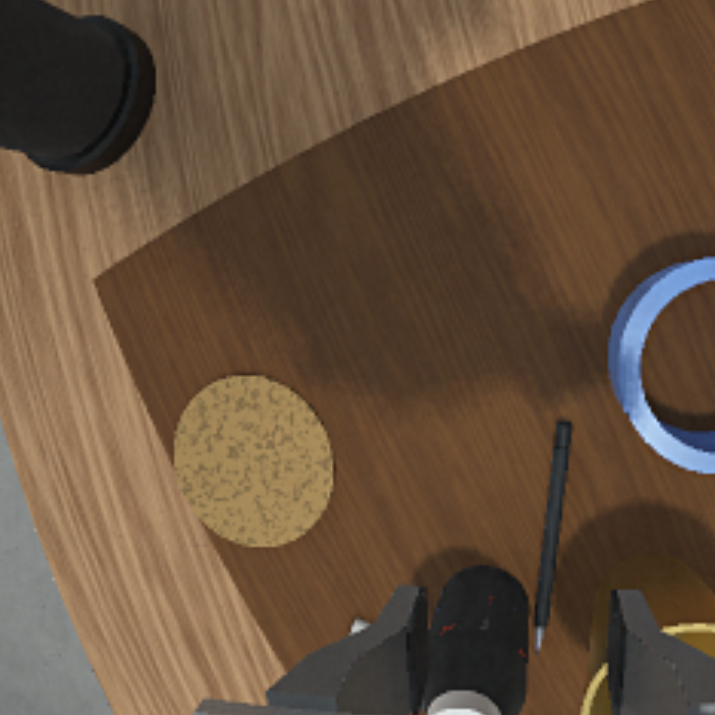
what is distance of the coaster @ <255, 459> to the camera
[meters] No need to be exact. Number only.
0.38

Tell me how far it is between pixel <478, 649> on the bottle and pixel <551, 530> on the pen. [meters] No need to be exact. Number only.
0.09

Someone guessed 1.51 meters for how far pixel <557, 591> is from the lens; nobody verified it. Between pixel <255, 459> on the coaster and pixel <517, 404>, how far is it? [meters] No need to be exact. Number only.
0.14

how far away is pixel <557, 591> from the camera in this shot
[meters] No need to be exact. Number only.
0.35

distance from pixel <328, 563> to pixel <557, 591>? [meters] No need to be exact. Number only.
0.12

